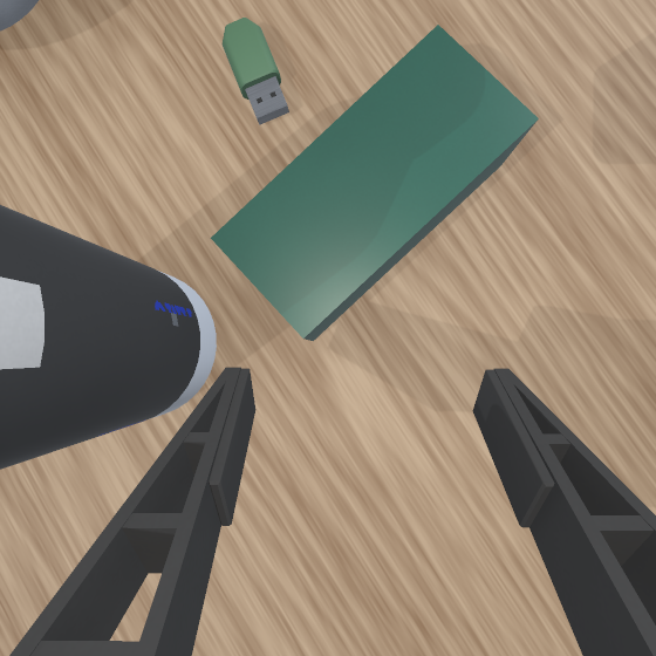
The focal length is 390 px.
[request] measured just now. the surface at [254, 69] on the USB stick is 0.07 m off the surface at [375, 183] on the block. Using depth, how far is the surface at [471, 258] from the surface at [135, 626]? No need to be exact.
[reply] 0.18 m
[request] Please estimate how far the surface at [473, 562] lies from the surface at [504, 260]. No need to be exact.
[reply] 0.11 m
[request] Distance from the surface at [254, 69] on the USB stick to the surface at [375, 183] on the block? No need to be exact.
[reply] 0.07 m
